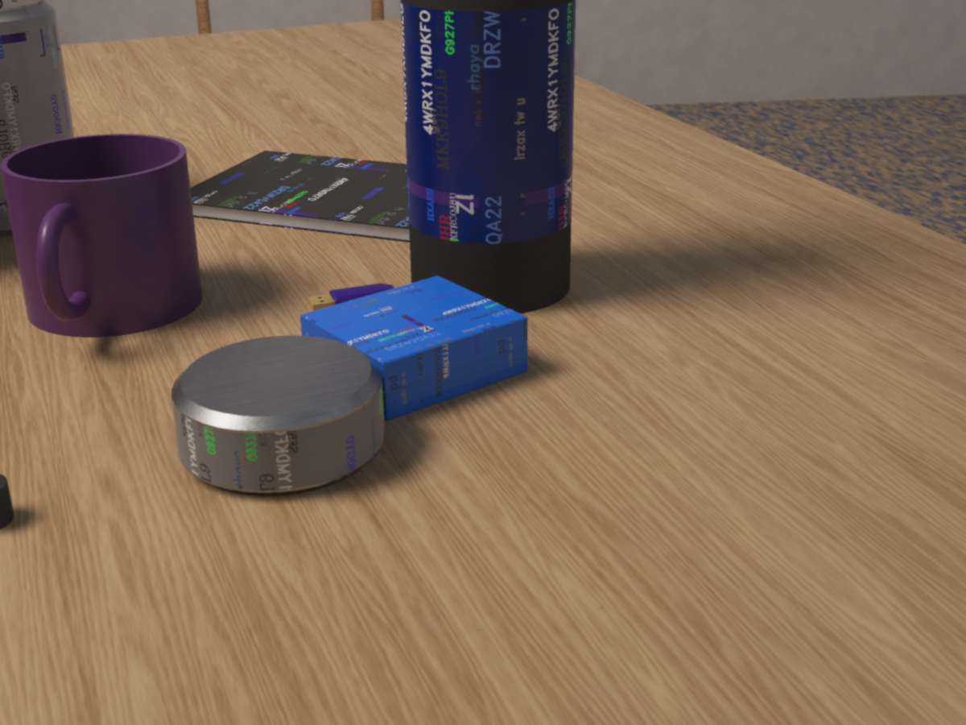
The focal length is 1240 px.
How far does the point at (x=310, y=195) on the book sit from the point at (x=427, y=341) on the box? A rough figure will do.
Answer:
0.3 m
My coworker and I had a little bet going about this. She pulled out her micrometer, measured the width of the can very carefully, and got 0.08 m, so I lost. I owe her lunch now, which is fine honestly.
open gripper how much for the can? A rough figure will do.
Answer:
0.08 m
